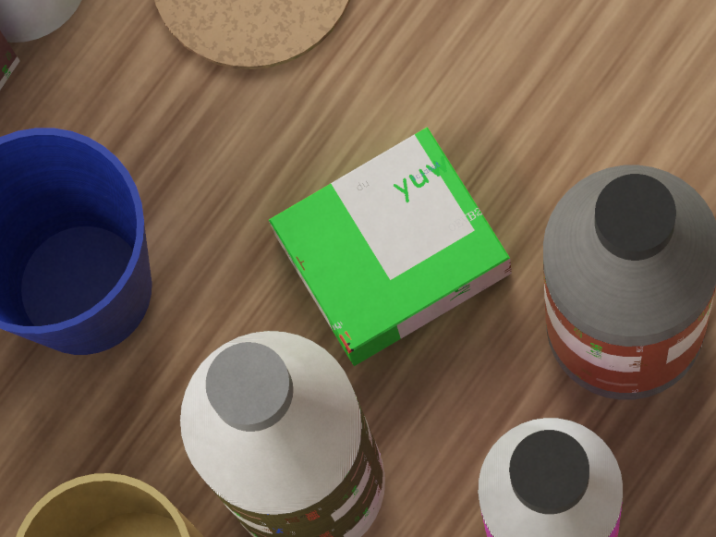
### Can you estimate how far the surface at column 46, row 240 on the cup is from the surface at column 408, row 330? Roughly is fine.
17 centimetres

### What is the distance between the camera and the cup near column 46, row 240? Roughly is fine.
108 centimetres

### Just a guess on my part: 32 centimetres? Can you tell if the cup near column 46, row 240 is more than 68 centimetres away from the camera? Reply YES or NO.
YES

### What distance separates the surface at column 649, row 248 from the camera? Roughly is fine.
89 centimetres

